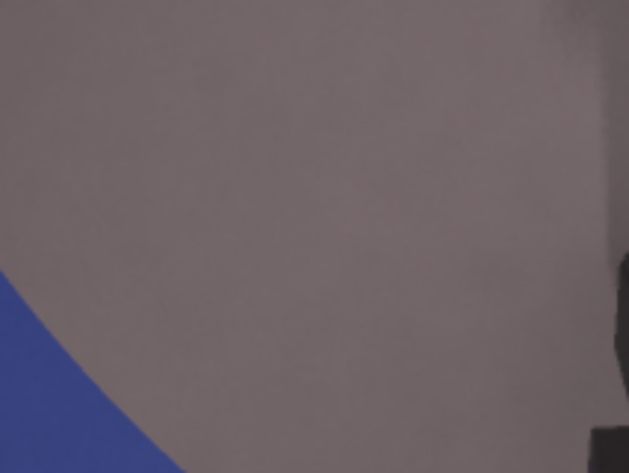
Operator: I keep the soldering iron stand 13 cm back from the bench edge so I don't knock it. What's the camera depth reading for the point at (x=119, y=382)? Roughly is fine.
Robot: Approx. 15 cm.
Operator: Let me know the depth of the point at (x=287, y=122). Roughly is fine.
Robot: Approx. 14 cm.
